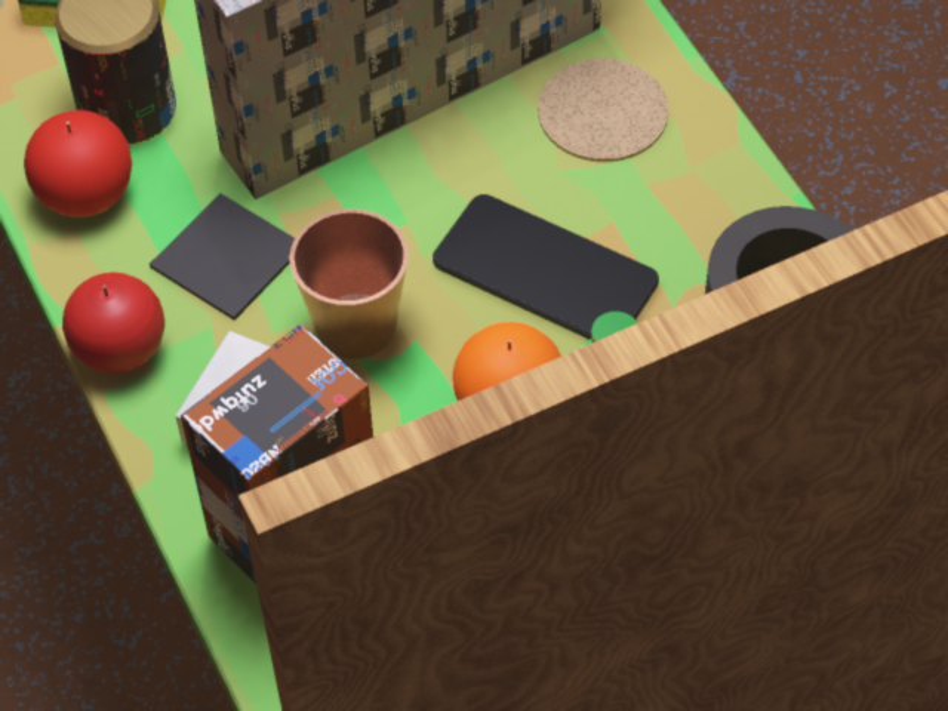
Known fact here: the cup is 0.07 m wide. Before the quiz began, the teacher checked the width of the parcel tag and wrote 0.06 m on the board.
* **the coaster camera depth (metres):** 1.57
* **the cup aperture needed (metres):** 0.07
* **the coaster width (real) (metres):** 0.09
